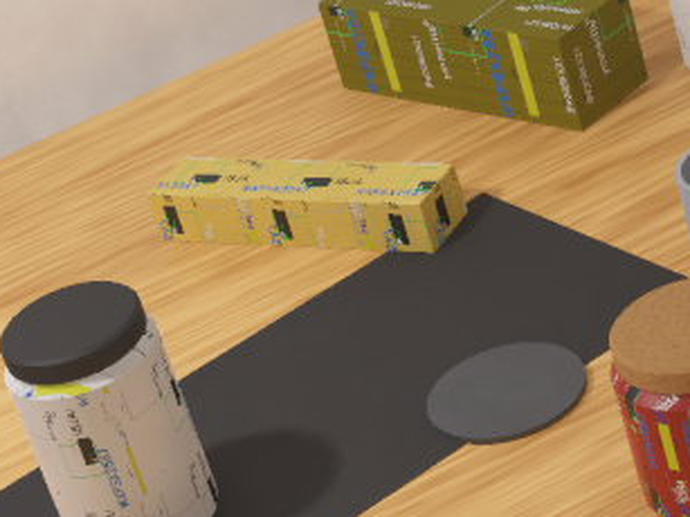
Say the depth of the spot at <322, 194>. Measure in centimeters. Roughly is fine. ~156 cm.
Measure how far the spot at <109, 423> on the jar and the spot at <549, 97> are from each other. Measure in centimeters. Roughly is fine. ~44 cm.
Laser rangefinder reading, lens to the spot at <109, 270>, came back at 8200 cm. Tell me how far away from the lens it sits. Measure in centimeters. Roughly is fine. That 8200 cm doesn't fit this picture. I'd estimate 163 cm.
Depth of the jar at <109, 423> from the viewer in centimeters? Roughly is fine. ~130 cm.
